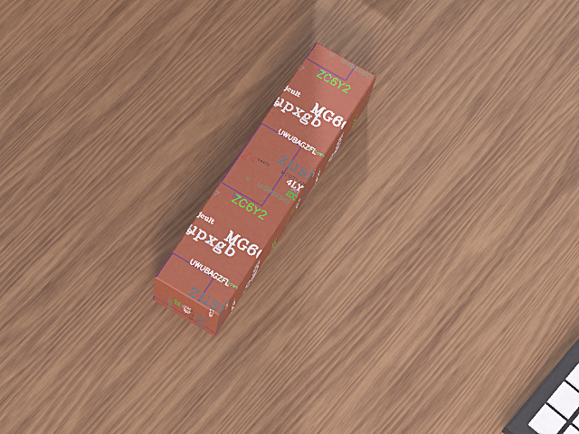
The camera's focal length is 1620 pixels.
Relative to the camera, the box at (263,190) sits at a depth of 97 cm.
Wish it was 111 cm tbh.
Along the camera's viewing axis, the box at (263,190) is 97 cm out.
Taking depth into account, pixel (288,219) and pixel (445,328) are 12 cm apart.
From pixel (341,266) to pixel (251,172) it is 8 cm.
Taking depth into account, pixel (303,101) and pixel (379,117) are 7 cm apart.
